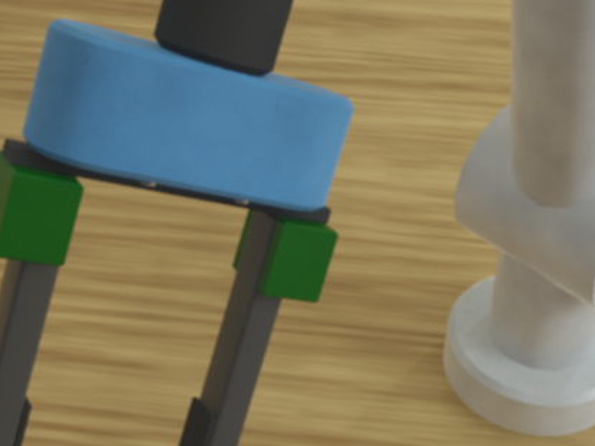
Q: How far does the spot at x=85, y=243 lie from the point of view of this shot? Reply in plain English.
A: 78.5cm or so.
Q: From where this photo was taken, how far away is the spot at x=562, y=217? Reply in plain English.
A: Depth: 56.6cm.
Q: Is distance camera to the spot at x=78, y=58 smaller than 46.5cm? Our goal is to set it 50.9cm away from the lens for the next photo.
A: yes
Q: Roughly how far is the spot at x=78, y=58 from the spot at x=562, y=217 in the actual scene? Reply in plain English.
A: Around 30.4cm.
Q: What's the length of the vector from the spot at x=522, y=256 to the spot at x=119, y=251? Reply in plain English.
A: The distance is about 30.4cm.
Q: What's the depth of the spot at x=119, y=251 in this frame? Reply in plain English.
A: It's about 77.8cm away.
